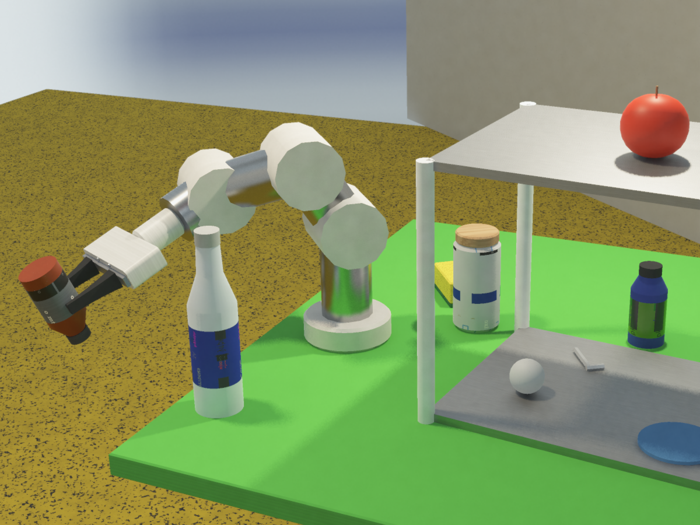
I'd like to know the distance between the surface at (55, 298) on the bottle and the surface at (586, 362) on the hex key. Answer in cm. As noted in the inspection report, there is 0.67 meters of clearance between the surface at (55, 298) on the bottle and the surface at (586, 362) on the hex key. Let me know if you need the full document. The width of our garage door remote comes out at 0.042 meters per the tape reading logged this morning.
67 centimetres
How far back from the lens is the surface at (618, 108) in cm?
483 centimetres
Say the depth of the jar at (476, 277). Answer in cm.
163 centimetres
